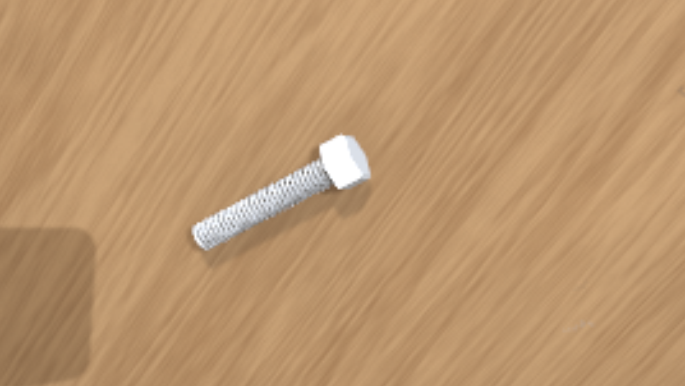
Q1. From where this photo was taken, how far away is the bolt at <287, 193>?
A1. ~22.1 centimetres

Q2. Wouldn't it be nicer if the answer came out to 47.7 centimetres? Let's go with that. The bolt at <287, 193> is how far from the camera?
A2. ~22.1 centimetres

